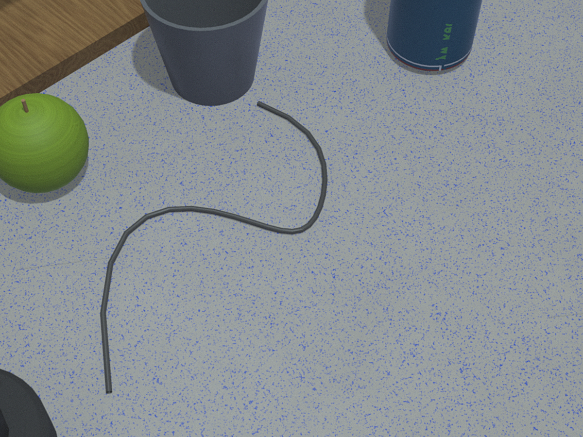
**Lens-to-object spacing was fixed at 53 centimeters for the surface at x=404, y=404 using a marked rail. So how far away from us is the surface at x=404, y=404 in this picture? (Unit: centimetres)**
53 centimeters

